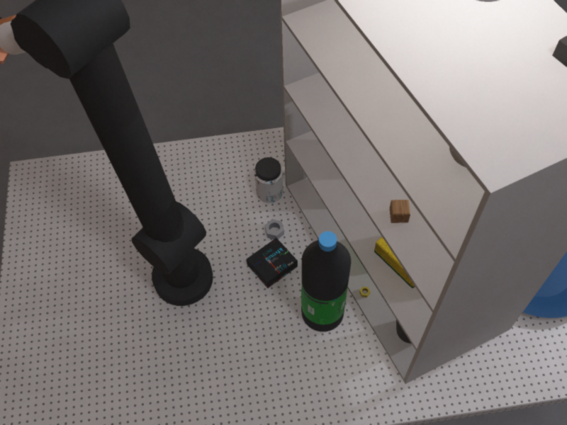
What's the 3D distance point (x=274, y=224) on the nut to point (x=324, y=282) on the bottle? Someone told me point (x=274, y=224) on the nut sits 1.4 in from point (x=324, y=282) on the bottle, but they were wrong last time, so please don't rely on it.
Approx. 13.6 in

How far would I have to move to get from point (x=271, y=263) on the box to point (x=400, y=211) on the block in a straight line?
Approx. 16.4 in

